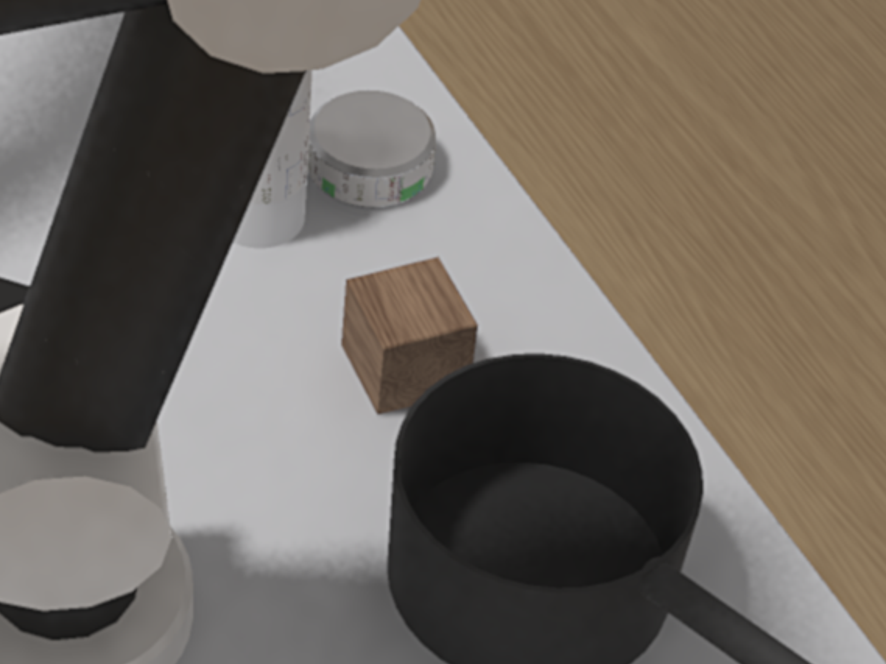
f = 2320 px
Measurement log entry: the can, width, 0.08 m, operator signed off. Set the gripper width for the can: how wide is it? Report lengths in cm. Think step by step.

Actual size = 8.0 cm (given)
No estimate is needed, so the answer is 8.0 cm.
